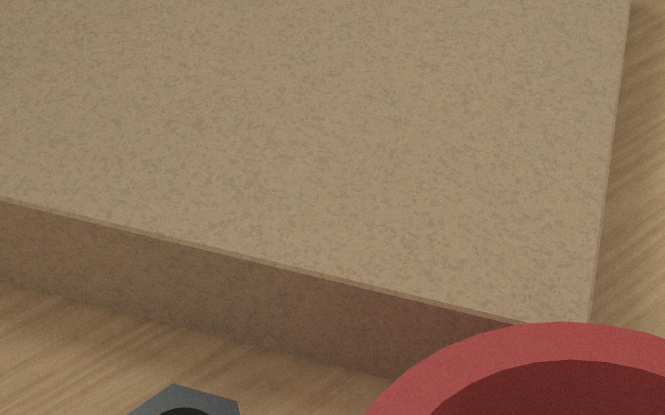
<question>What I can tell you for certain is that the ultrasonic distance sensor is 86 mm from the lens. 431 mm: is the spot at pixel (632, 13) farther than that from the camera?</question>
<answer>nope</answer>
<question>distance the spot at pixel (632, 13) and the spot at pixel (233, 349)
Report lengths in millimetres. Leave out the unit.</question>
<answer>197</answer>
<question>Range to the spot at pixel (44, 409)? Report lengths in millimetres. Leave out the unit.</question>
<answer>229</answer>
